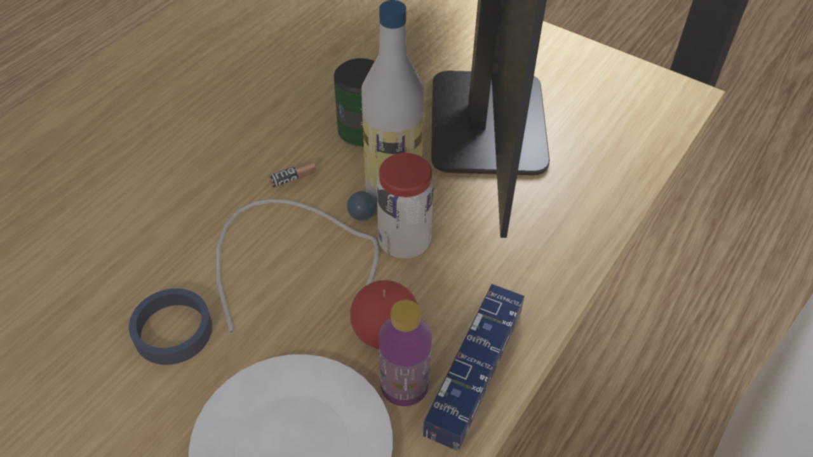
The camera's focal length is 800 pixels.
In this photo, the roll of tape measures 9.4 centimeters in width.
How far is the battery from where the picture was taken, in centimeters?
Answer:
115 centimeters
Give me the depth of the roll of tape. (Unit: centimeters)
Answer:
100.9 centimeters
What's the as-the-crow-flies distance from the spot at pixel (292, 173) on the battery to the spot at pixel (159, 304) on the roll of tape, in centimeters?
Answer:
26.8 centimeters
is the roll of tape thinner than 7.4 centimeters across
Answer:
No
